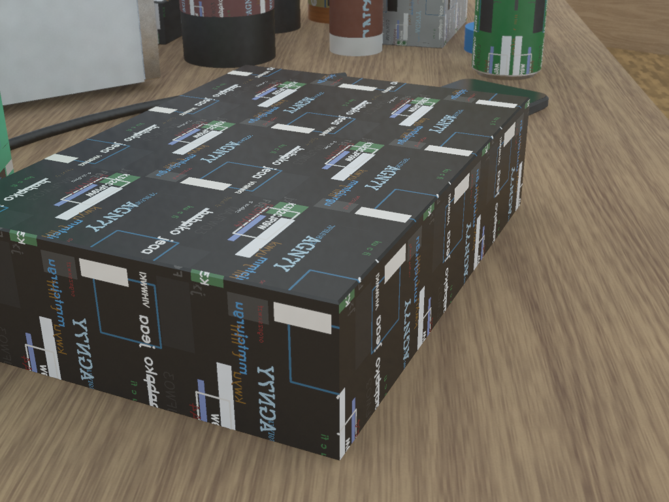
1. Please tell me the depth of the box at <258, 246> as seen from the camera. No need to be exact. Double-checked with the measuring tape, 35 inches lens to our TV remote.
12 inches
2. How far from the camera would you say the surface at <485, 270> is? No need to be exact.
16 inches
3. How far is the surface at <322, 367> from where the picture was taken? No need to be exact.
11 inches
